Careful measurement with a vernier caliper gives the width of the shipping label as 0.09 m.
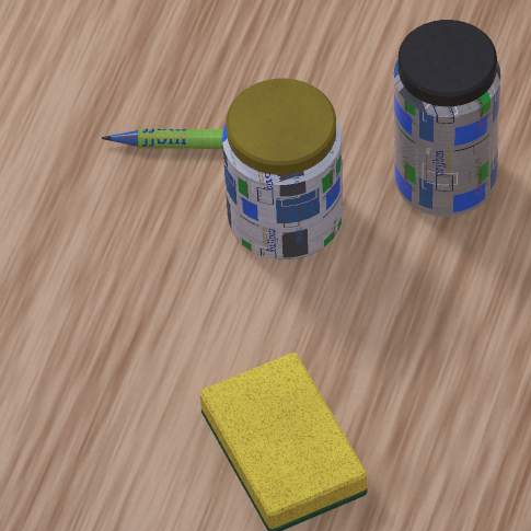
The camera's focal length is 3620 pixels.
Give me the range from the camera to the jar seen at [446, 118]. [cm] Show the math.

Physical span ≈ 7.3 cm
Edges: (394, 118), (498, 118)
Apparent span = 498 − 394 = 104 px
Distance from the camera = focal length × physical span / apparent span = 3620 × 7.3 / 104 = 254.1 cm
